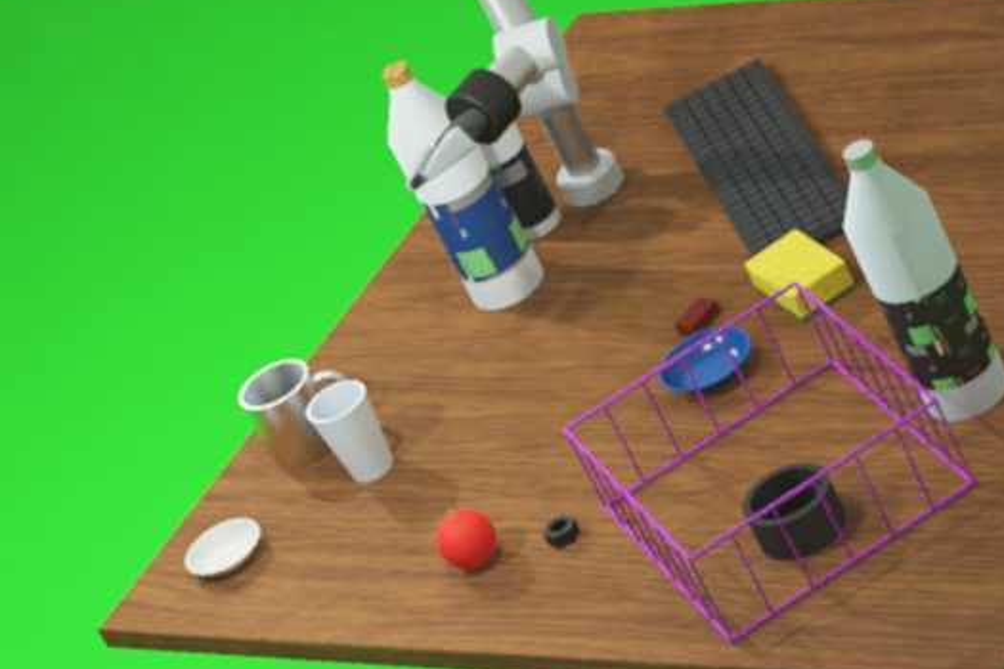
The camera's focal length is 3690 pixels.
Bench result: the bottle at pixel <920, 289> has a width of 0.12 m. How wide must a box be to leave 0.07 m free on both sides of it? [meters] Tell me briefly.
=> That would be 0.26 m.
